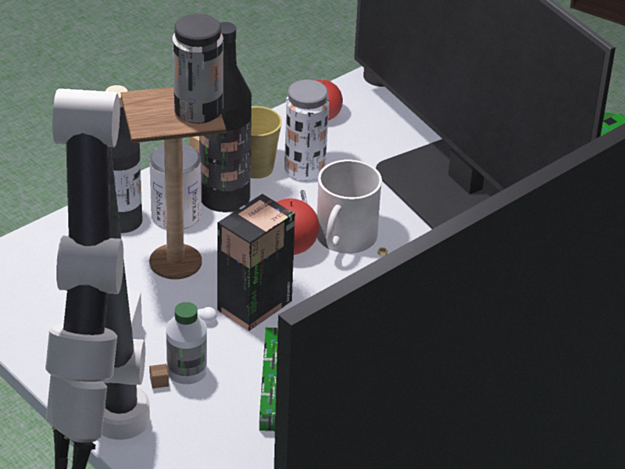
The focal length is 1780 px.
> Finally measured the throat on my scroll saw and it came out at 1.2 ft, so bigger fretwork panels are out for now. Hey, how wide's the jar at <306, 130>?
About 0.2 ft
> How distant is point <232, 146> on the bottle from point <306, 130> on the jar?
About 0.4 ft
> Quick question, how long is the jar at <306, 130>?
About 0.5 ft
